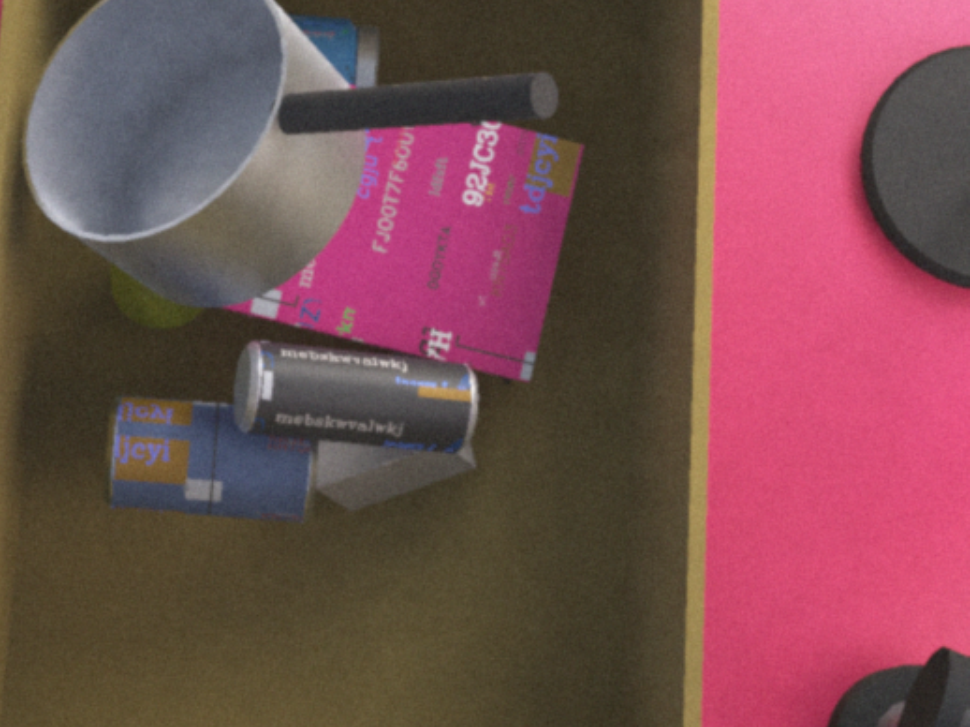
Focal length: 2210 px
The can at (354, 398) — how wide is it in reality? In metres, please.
Around 0.05 m.
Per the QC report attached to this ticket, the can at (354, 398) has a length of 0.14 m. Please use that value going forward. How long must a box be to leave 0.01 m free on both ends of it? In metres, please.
0.16 m.
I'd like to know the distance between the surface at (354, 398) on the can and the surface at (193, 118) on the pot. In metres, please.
Around 0.2 m.
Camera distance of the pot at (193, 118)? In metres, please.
Around 1.31 m.
